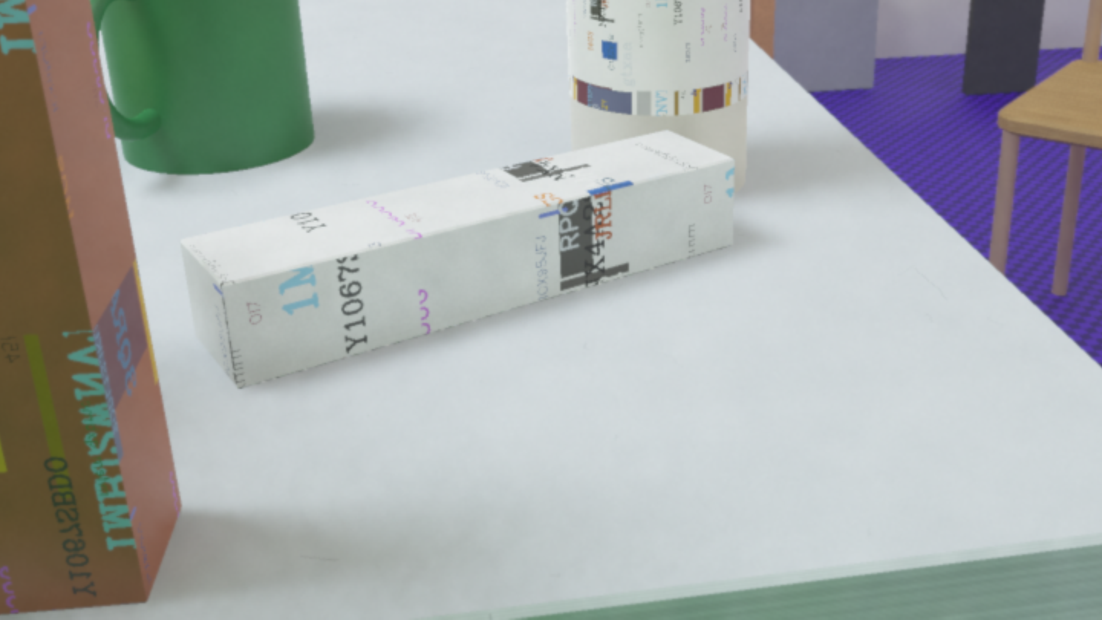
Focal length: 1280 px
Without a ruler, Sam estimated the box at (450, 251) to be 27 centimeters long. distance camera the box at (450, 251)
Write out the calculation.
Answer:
True size ≈ 19.5 cm
Opposite edges: (193, 317), (732, 196)
Size in pixels = sqrt((732 - 193)^2 + (317 - 196)^2) = 552 px
Distance from the camera = focal length * true size / size in pixels = 1280 * 19.5 / 552 = 45.2 cm
